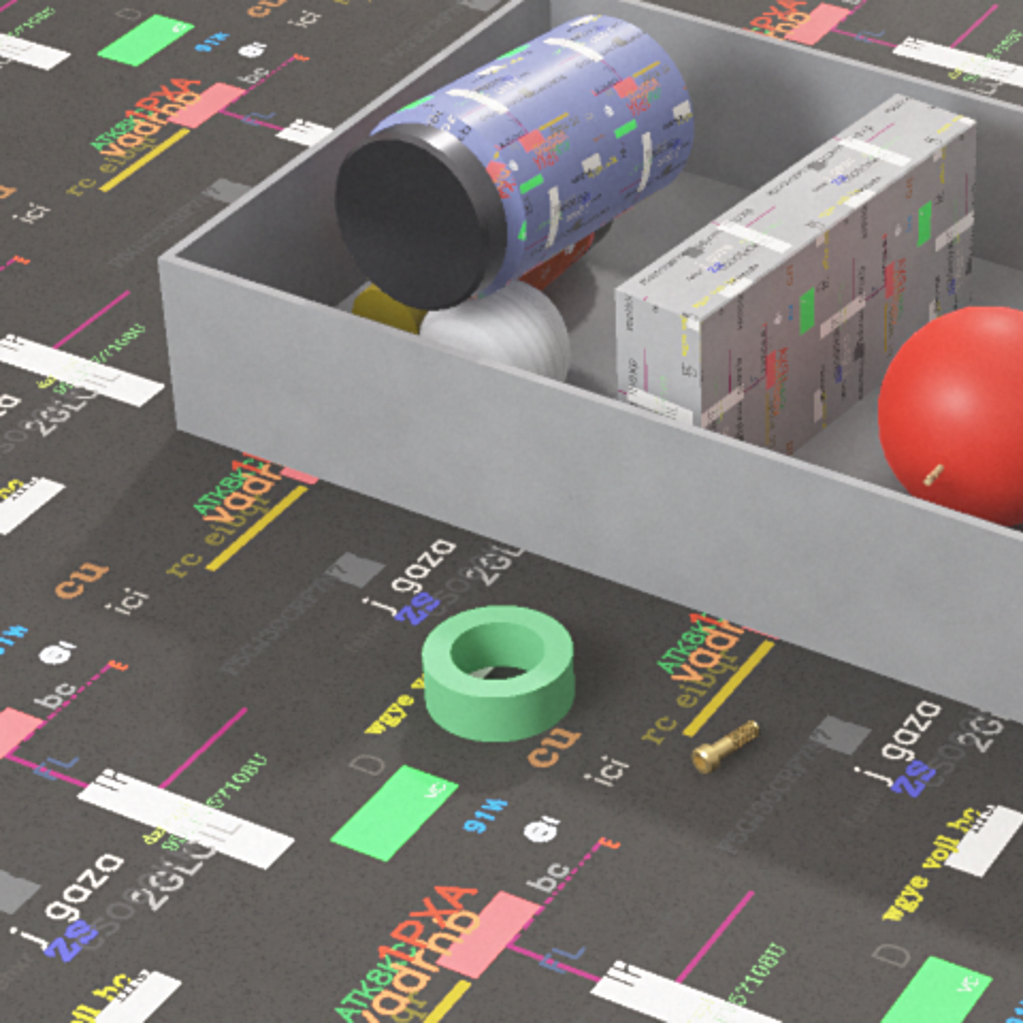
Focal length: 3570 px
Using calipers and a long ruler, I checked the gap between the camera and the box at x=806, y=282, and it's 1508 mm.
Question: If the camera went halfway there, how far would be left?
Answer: 754 mm

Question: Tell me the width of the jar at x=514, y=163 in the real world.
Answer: ~84 mm

